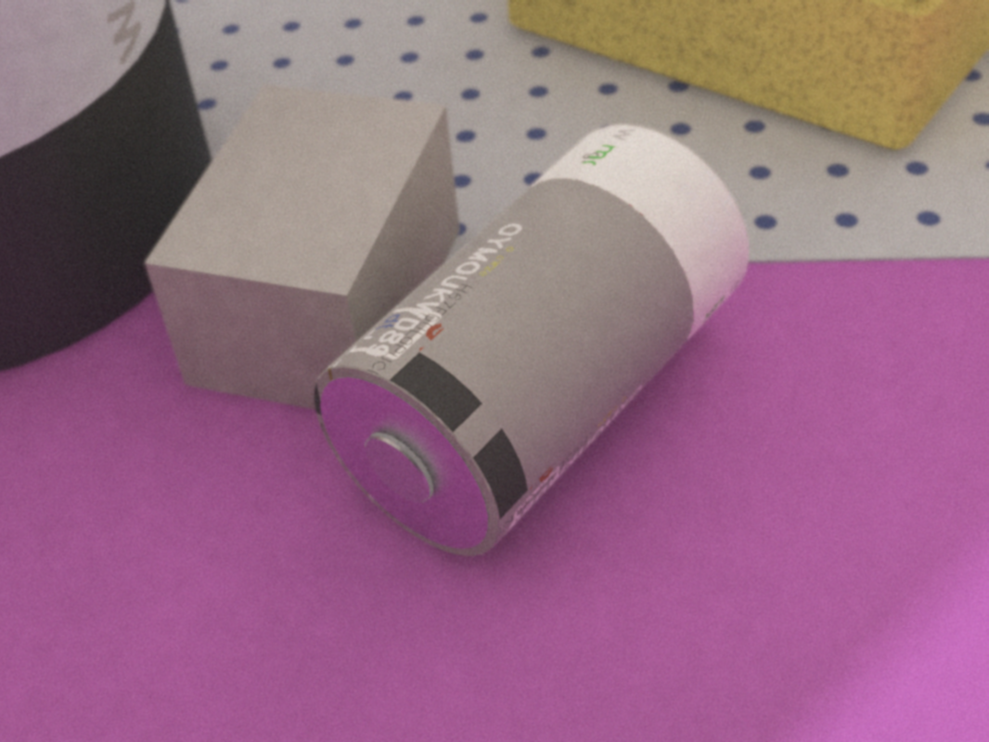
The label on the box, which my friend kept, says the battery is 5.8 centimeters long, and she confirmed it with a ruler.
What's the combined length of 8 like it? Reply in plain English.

That comes to 46.4 centimeters.

